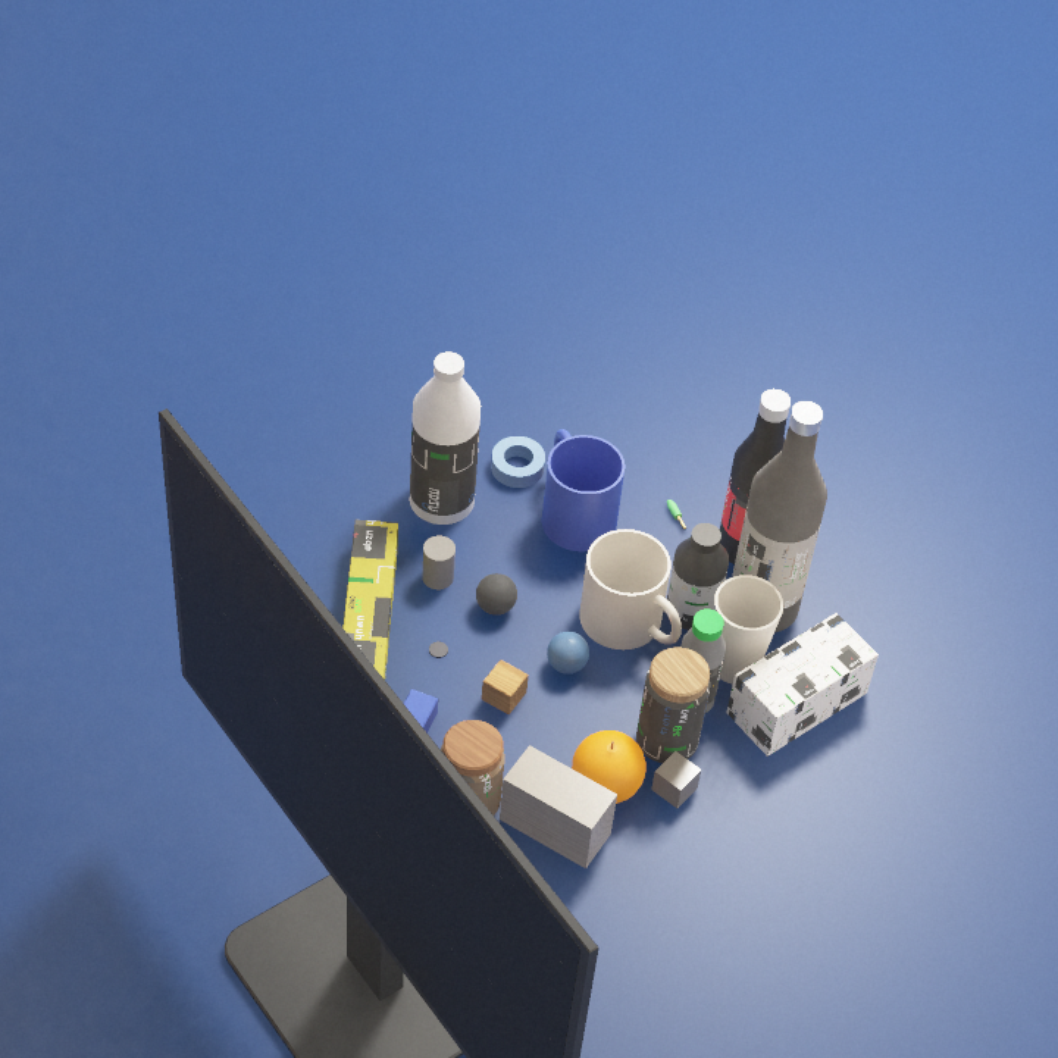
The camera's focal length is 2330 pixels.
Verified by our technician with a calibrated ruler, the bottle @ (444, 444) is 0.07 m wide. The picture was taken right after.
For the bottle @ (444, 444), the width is 0.07 m.
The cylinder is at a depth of 2.46 m.
